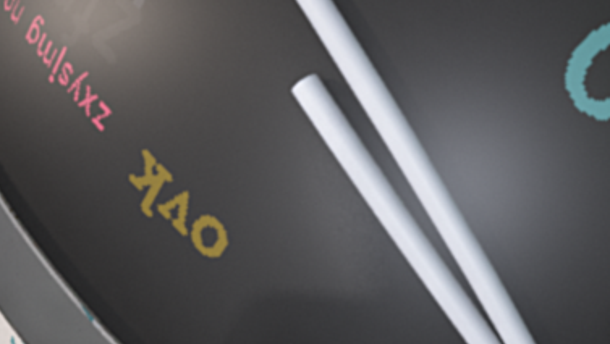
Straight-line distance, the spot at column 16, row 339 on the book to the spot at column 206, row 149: 5.8 cm.
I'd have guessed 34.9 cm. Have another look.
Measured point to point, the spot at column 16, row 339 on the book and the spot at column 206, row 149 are 5.8 cm apart.
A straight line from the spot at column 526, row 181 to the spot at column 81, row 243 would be 9.2 cm long.
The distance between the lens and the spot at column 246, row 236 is 8 cm.
